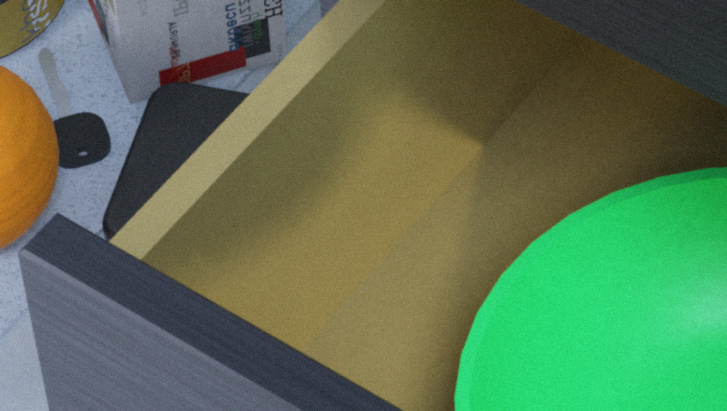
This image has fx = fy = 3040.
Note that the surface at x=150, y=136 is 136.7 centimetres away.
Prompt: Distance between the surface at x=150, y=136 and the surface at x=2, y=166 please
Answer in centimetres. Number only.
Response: 9.9

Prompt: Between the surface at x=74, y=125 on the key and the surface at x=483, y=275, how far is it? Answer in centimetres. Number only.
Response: 48.7

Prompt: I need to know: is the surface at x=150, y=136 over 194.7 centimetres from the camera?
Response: No

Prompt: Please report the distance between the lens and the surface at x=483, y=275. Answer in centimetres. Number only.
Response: 92.8

